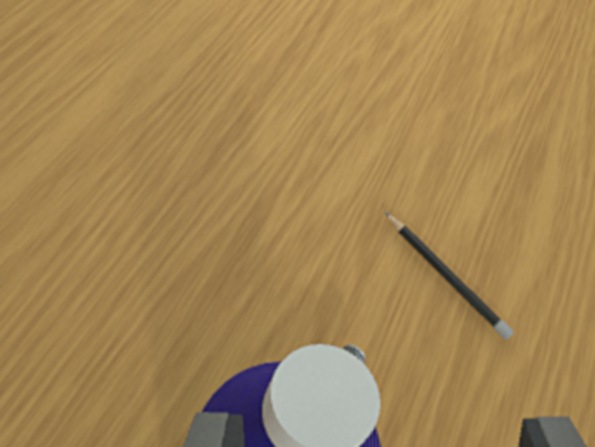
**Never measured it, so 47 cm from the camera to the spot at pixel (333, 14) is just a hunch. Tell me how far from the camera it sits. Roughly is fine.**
54 cm

